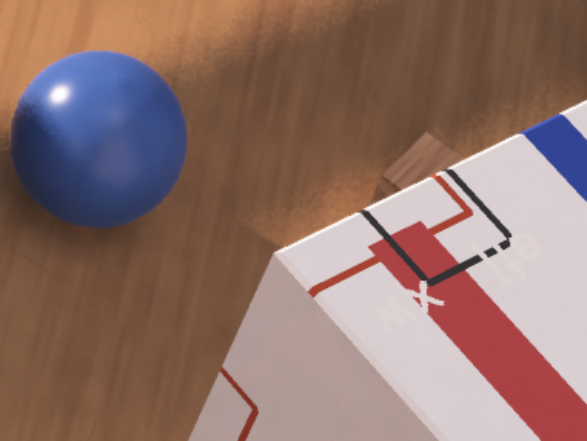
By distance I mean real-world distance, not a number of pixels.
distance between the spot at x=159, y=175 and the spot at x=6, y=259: 0.04 meters.
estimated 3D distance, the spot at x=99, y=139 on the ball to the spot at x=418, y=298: 0.37 meters.
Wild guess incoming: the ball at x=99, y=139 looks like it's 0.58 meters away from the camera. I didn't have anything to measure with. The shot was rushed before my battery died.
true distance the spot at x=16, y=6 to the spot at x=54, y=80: 0.07 meters.
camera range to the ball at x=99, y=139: 0.94 meters.
